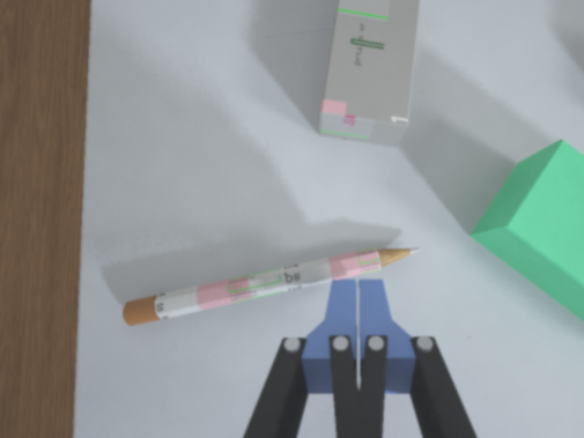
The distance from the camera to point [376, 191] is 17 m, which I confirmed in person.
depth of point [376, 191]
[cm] About 17.2 cm, going by the photo. Is 17 m a typo?
